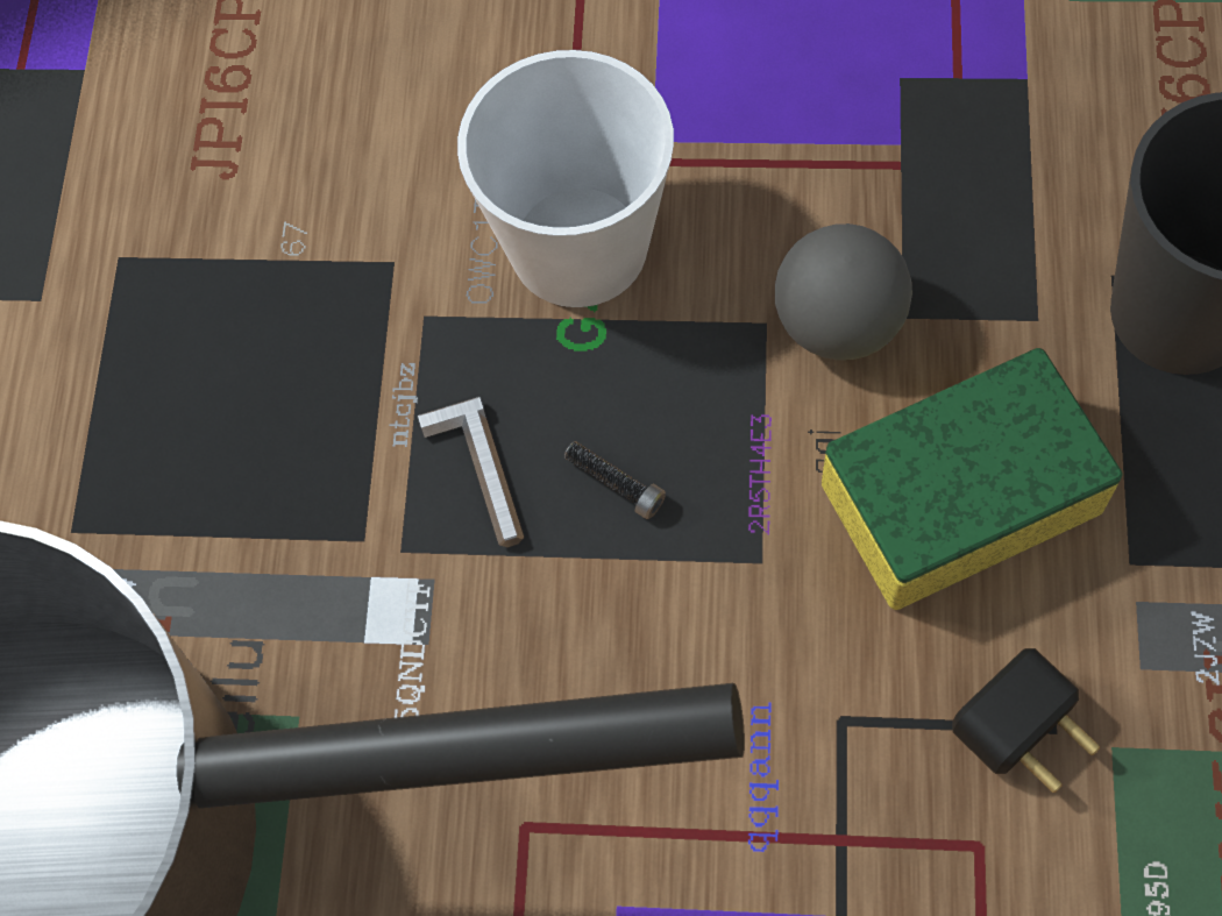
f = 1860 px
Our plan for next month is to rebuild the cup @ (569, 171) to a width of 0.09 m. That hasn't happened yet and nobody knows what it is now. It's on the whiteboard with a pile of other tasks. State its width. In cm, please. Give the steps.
Distance from the camera ≈ 66.3 cm
Edges: (458, 149), (660, 199)
Apparent span = √((660 − 458)² + (199 − 149)²) = 208 px
True span = distance from the camera × apparent span ÷ focal length = 66.3 × 208 ÷ 1860 = 7.4 cm
